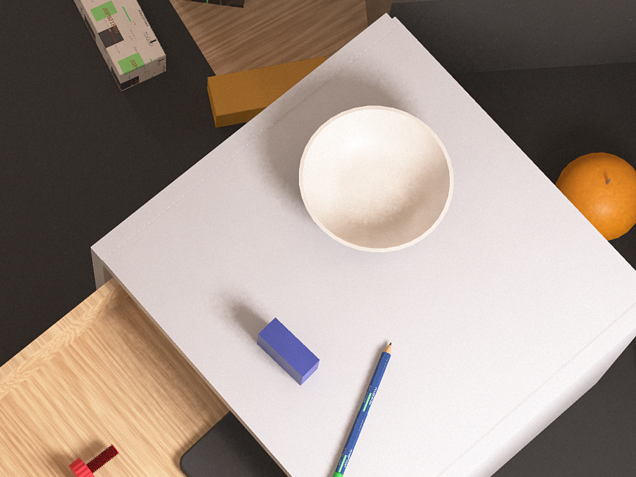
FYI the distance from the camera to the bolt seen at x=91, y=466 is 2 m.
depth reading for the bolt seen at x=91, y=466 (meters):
2
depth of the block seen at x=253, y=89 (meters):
2.36
